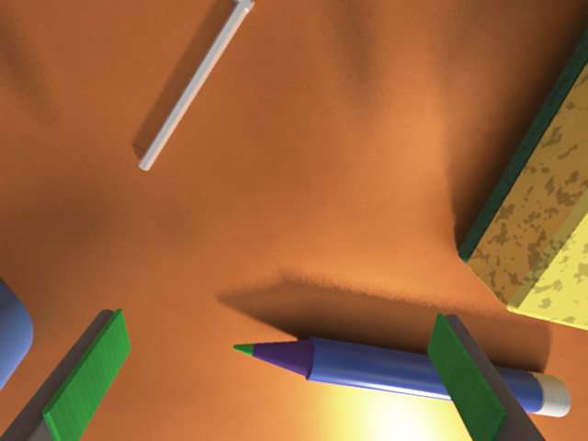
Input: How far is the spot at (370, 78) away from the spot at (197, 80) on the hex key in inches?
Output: As the crow flies, the spot at (197, 80) on the hex key to the spot at (370, 78) is 2 in.
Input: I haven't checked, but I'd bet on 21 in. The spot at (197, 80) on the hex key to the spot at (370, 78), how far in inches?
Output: A straight line from the spot at (197, 80) on the hex key to the spot at (370, 78) would be 2 in long.
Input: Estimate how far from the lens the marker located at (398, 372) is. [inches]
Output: The marker located at (398, 372) sits 5.1 in from the camera.
